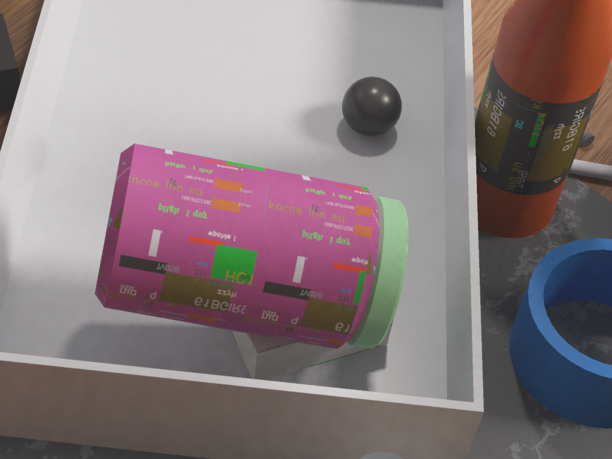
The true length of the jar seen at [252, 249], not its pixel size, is 145 mm.
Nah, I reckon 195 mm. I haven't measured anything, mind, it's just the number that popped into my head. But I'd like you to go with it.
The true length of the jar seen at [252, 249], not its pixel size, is 145 mm.
